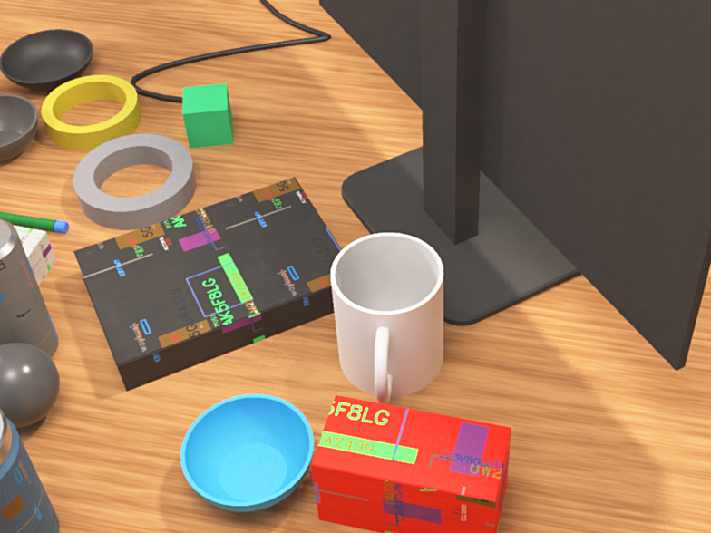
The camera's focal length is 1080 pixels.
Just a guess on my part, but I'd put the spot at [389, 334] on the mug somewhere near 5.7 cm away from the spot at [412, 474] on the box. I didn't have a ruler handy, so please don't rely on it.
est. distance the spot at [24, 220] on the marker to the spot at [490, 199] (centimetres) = 43.9
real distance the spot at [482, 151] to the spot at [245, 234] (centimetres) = 22.3
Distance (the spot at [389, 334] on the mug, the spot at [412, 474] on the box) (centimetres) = 11.8
